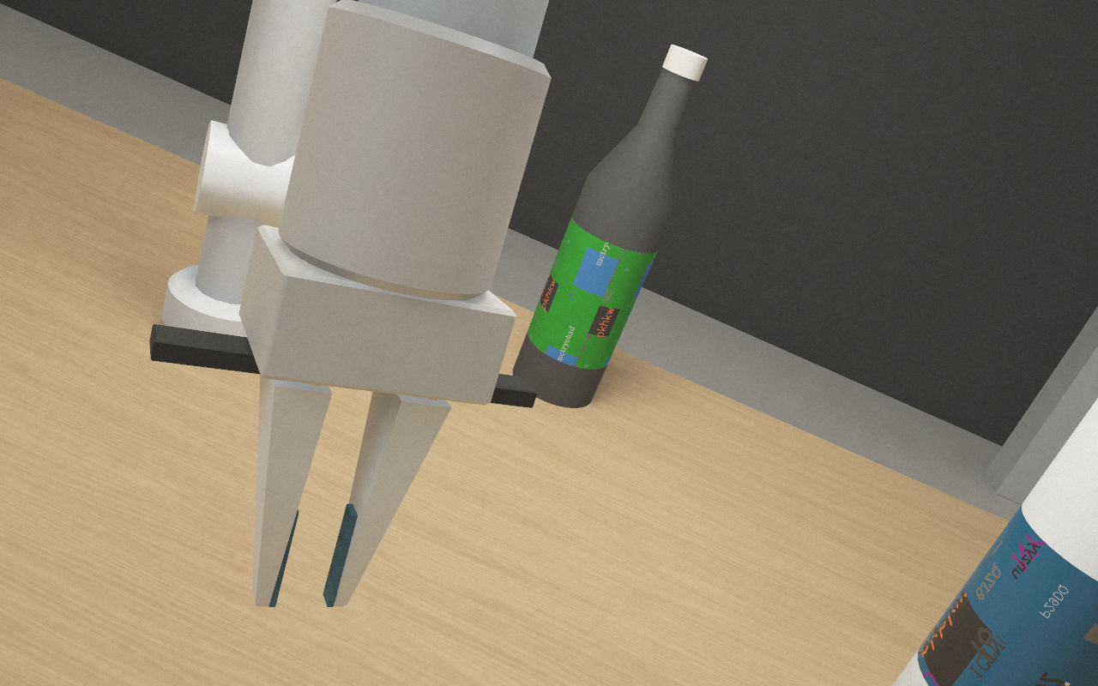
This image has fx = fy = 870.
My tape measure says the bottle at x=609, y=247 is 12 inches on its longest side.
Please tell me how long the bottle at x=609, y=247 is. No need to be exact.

It's 12 inches long.

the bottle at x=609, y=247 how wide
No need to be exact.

3 inches wide.

